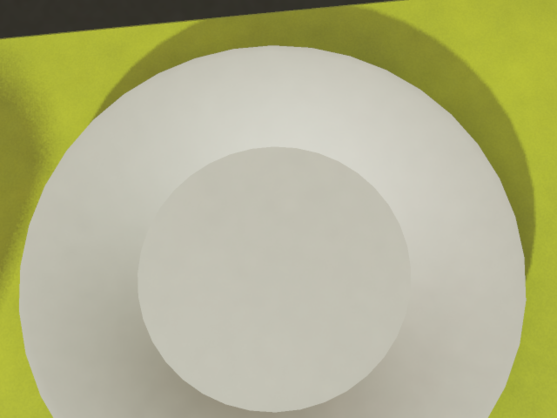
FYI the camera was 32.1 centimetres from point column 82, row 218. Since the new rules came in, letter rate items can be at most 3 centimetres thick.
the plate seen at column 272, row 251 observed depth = 32.3 centimetres
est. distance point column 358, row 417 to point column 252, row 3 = 63.1 centimetres
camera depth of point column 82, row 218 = 32.1 centimetres
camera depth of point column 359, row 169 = 33.5 centimetres
